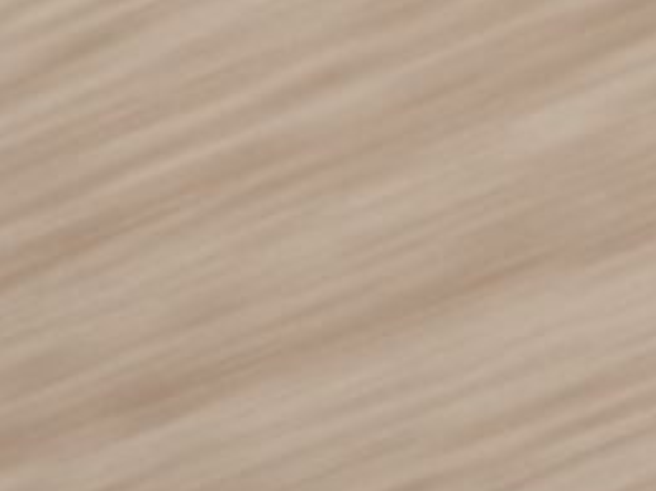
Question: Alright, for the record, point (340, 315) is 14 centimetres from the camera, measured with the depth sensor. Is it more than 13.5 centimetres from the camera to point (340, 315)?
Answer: yes

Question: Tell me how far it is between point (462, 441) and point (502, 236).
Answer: 2 centimetres

